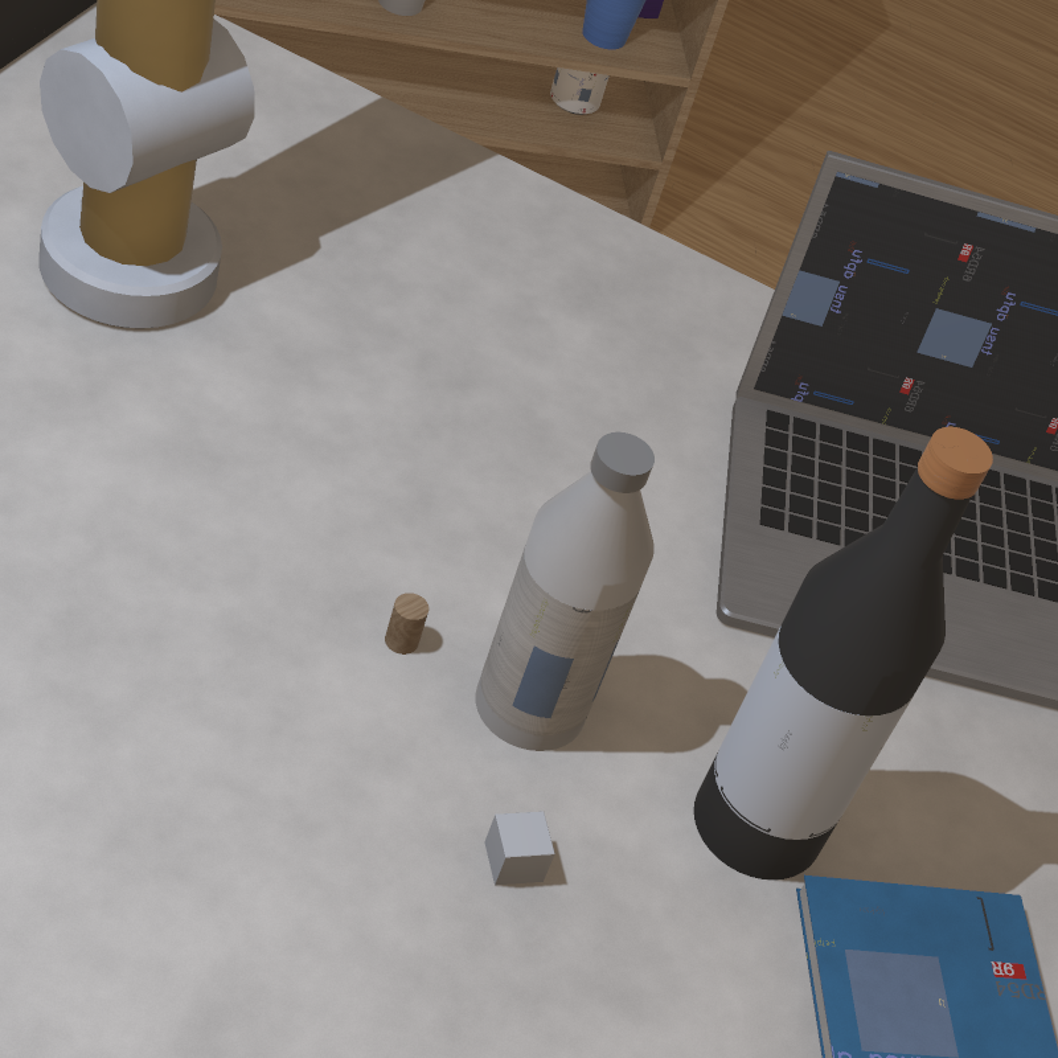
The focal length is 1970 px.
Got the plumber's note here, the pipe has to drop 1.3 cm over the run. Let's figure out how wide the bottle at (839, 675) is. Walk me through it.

Depth ≈ 97.7 cm
Endpoints: (786, 617), (920, 684)
Apparent size = √((920 - 786)² + (684 - 617)²) = 150 px
Actual size = depth · apparent size / focal length = 97.7 · 150 / 1970 = 7.4 cm
